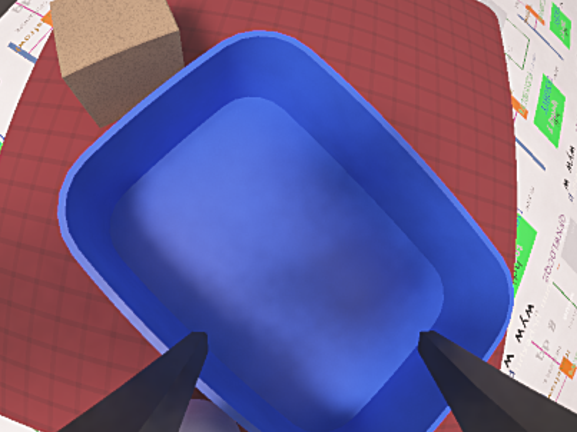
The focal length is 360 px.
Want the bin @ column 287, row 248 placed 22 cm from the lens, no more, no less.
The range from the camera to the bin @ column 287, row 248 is 21.5 cm.
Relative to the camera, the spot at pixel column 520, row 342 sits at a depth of 24 cm.
